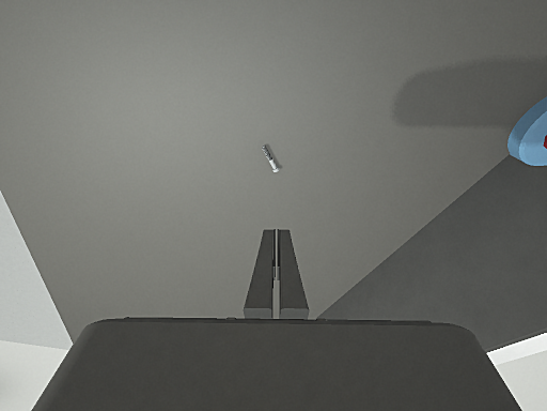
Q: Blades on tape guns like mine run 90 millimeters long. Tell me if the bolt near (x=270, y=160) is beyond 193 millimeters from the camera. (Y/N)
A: Y.
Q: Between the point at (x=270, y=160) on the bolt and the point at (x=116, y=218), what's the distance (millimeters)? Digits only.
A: 289
